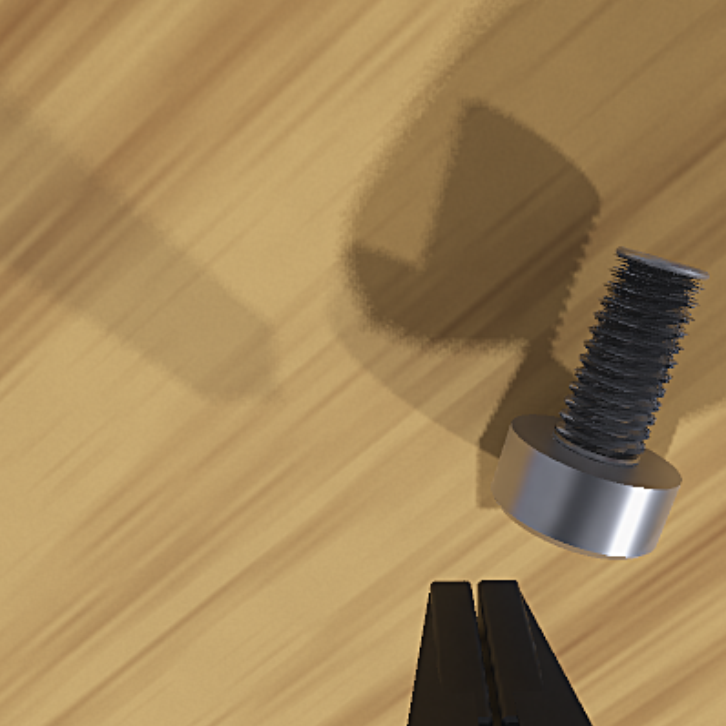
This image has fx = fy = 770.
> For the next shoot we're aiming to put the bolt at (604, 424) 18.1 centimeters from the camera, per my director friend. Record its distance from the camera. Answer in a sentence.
The bolt at (604, 424) sits about 12.5 centimeters away.
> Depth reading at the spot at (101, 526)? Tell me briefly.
About 15.8 centimeters from the camera.
